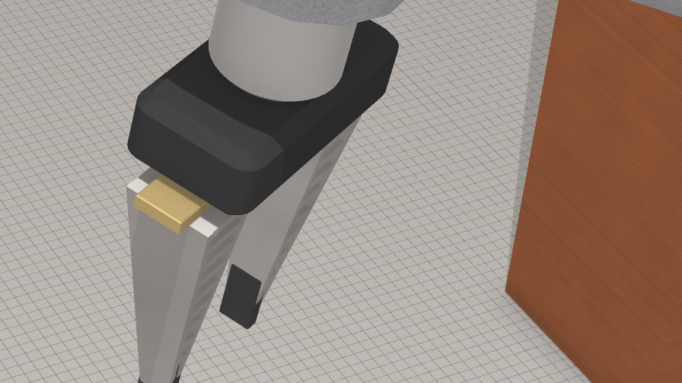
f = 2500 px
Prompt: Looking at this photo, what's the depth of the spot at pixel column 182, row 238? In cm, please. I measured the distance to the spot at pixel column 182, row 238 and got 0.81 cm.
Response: I think there's been a mix-up: it looks like 86.9 cm, not 0.81 cm.

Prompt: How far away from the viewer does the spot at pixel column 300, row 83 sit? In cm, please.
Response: 85.4 cm

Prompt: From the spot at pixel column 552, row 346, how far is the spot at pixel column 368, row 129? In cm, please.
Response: 41.3 cm

